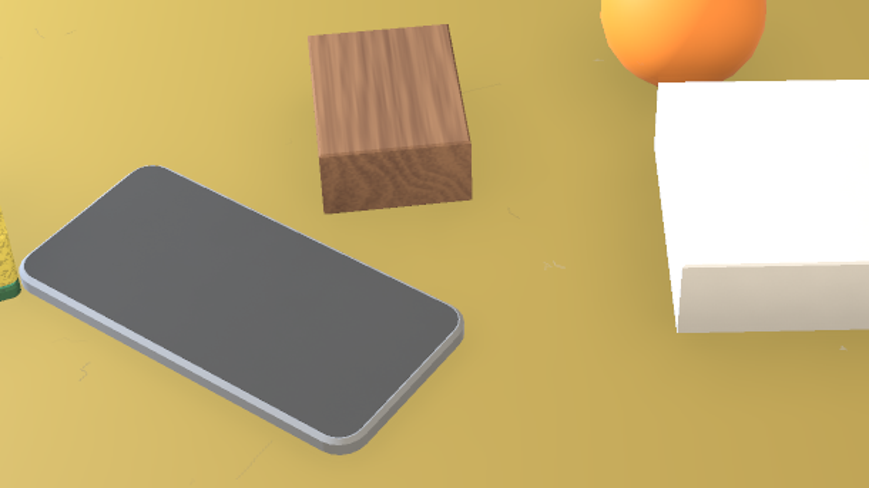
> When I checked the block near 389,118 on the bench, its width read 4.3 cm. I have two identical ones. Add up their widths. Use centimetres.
8.6 cm
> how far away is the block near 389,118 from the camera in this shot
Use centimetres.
~54.4 cm
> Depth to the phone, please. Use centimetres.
~50.7 cm
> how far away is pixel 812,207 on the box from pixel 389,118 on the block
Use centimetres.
~12.7 cm
